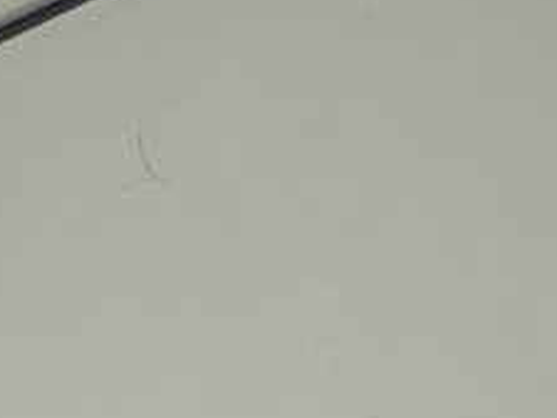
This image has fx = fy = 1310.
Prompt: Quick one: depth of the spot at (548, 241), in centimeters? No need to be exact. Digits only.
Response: 39

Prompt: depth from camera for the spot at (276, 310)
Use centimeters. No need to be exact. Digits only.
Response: 39

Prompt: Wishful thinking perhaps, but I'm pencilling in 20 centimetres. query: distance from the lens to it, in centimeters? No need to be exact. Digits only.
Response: 39

